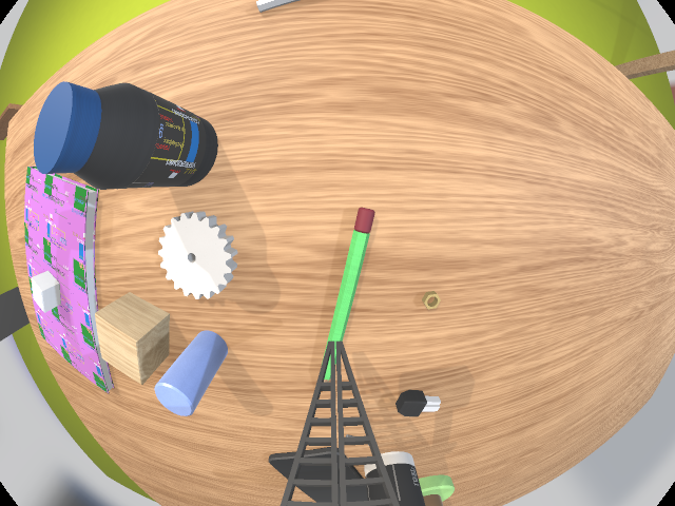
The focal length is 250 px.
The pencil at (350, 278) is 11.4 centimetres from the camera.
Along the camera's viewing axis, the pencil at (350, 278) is 11.4 centimetres out.
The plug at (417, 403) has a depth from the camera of 12.8 centimetres.
